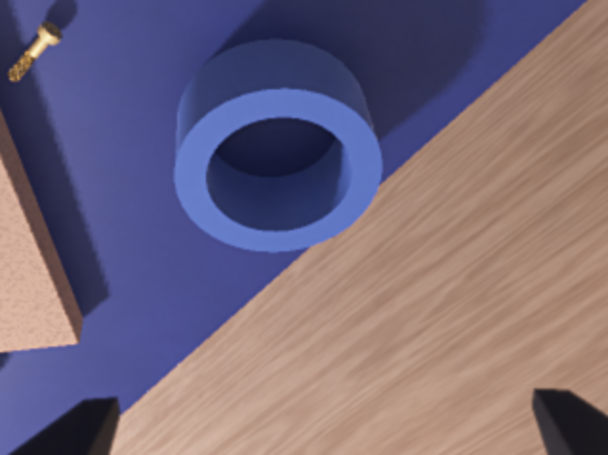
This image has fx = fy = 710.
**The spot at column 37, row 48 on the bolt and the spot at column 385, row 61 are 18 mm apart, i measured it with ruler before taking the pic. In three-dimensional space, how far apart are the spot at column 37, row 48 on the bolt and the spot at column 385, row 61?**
That 18 mm doesn't fit this picture. I'd estimate 18 cm.

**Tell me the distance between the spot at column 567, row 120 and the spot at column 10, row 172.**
roughly 59 cm

